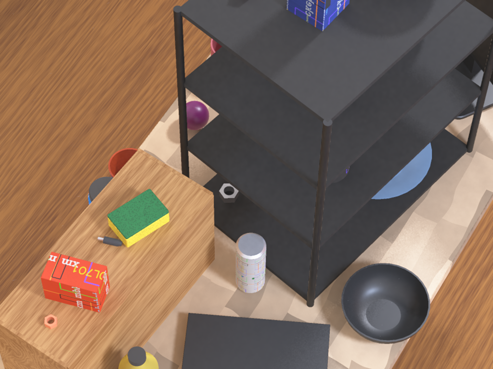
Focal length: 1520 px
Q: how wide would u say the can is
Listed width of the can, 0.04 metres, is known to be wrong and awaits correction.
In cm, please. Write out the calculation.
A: Depth ~ 266.2 cm
Edges: (236, 262), (265, 263)
Size in the image = sqrt((265 - 236)**2 + (263 - 262)**2) = 29 px
True size = depth * size in the image / focal length = 266.2 * 29 / 1520 = 5.1 cm
